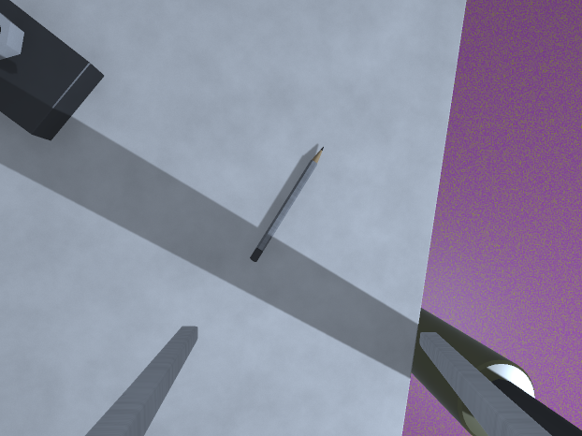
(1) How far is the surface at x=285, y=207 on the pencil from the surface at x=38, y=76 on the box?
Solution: I get 9.6 inches.
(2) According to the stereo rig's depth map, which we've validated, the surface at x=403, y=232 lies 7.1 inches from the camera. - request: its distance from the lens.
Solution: Depth: 7.1 inches.
